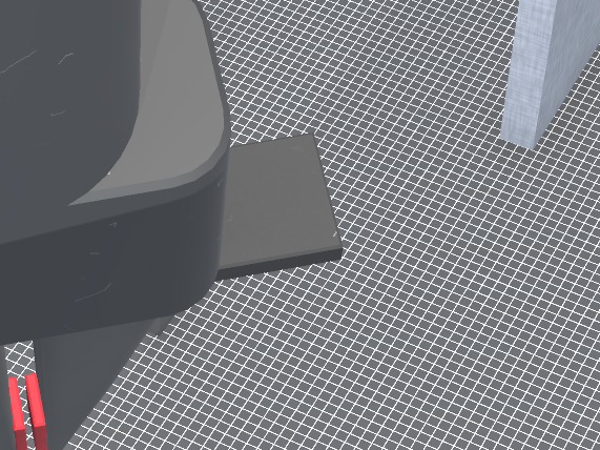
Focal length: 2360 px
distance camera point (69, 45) Approx. 0.313 meters
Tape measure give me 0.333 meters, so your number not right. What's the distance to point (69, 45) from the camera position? 0.333 meters
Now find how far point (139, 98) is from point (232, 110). Approx. 1.895 meters
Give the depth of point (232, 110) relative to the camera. Approx. 2.278 meters
